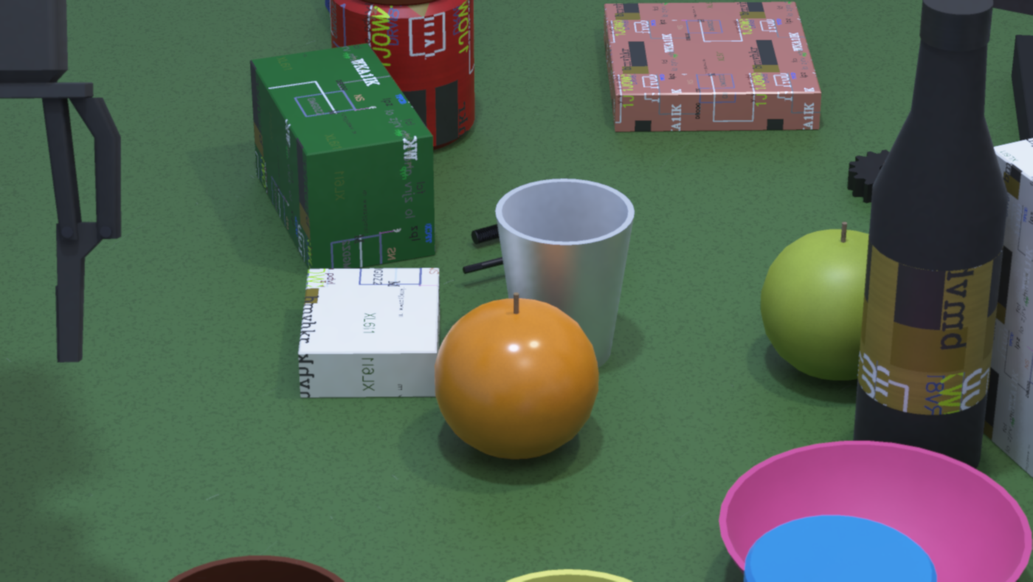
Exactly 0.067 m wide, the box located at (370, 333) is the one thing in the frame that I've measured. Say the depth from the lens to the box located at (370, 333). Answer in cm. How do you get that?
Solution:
True span ~ 6.7 cm, as given
Edge pixels: (301, 333), (438, 332)
Span in pixels = sqrt((438 - 301)**2 + (333 - 332)**2) = 137 px
Focal length ~ 2560 px
Distance = focal length * true span / span in pixels = 2560 * 6.7 / 137 = 125.2 cm
